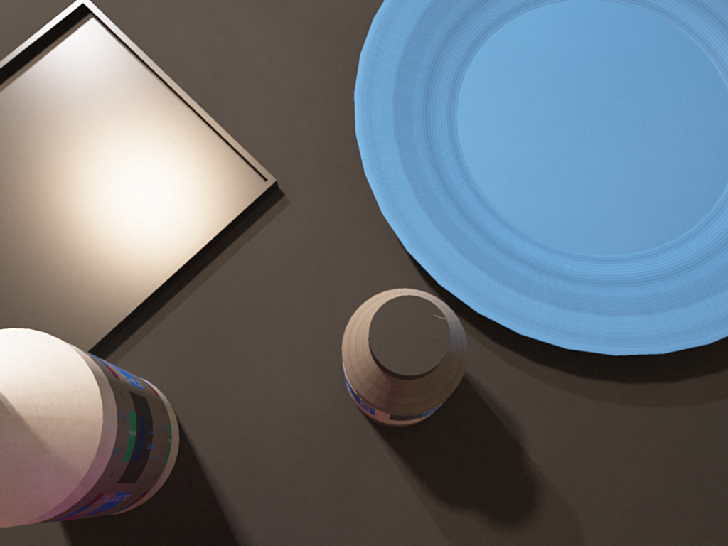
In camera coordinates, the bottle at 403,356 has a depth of 281 mm.
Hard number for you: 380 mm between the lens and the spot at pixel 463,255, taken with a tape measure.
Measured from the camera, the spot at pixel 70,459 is 252 mm away.
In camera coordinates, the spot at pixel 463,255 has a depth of 380 mm.
